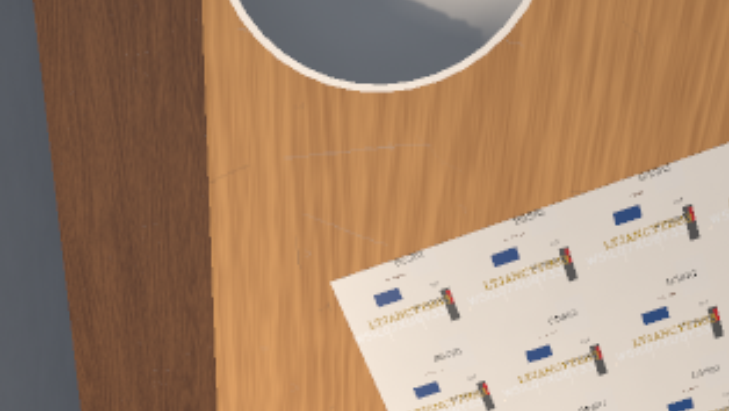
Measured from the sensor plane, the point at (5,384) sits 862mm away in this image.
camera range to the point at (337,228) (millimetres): 339
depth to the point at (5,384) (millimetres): 862
